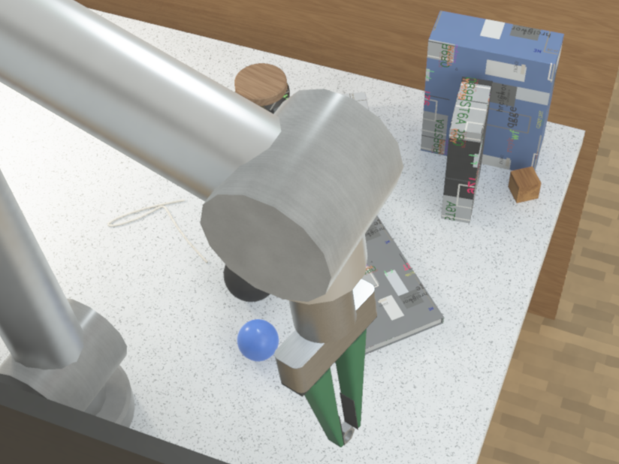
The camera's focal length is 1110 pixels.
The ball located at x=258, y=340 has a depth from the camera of 1250mm.
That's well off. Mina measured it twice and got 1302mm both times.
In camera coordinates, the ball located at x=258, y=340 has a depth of 1302mm.
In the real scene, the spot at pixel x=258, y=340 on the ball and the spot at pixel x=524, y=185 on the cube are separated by 425mm, point to point.
